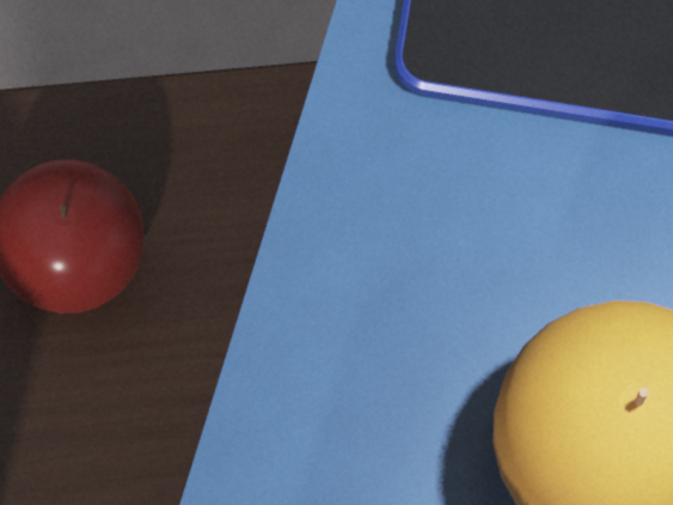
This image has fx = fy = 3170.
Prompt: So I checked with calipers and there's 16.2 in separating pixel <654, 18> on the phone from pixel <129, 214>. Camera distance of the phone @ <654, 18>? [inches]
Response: 37 in.

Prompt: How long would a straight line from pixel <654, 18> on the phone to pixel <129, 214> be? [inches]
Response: 16.2 in.

